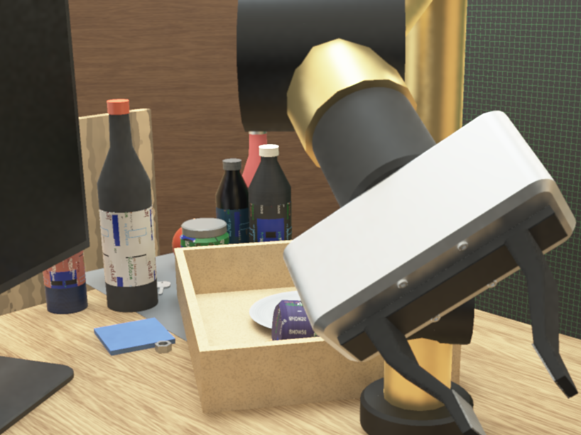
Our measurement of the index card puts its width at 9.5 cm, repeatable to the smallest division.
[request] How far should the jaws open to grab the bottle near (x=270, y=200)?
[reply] Around 6.5 cm
